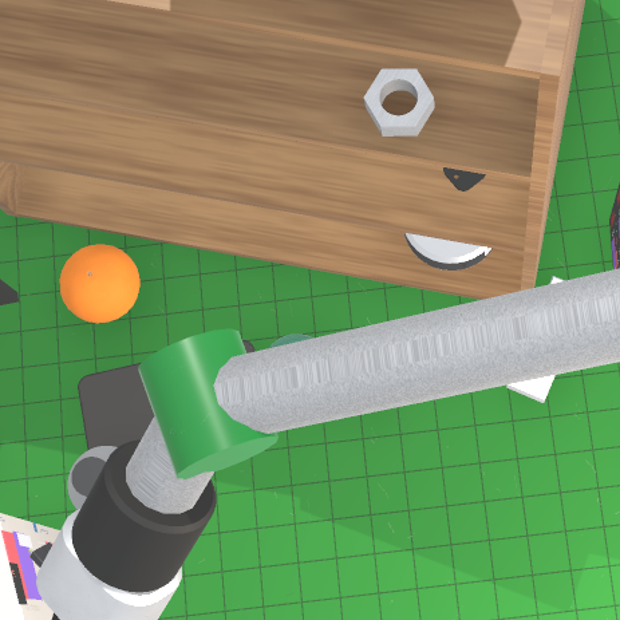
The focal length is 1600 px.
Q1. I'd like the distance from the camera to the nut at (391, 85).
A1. 101 cm

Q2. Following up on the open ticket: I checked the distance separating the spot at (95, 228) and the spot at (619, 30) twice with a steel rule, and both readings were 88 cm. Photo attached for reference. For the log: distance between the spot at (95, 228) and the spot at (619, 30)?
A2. 88 cm

